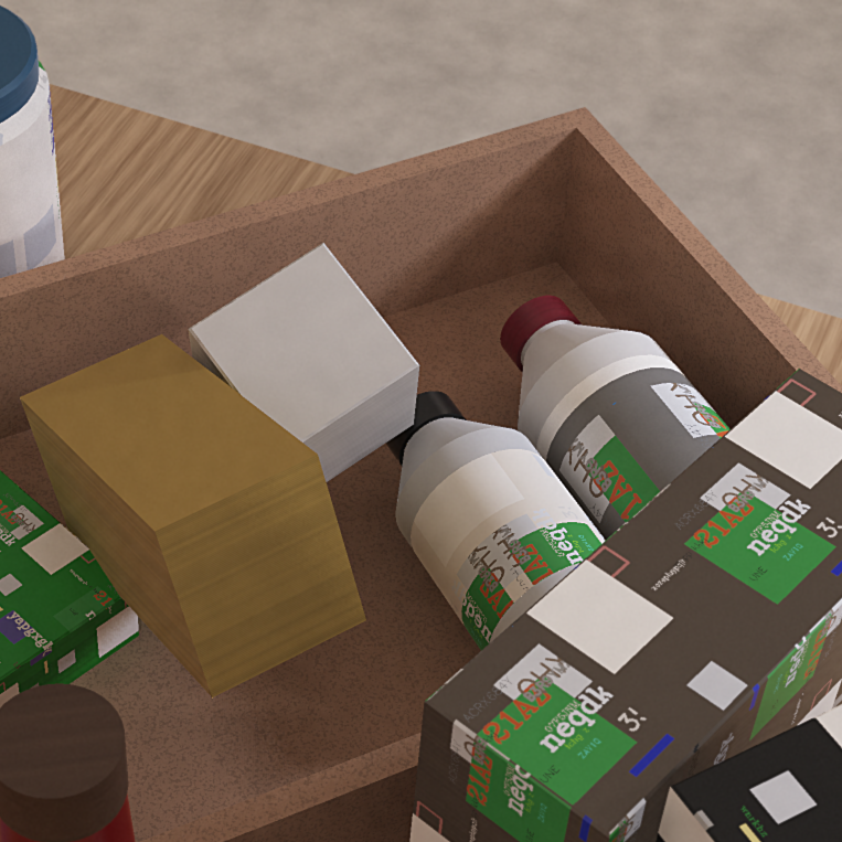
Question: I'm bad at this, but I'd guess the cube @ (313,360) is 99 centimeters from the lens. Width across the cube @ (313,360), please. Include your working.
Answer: Distance from the camera ≈ 71.8 cm
Endpoints: (259, 408), (379, 314)
Span in pixels = √((379 − 259)² + (408 − 314)²) = 152 px
Focal length ≈ 2080 px
True span = distance from the camera × span in pixels / focal length = 71.8 × 152 / 2080 = 5.2 cm
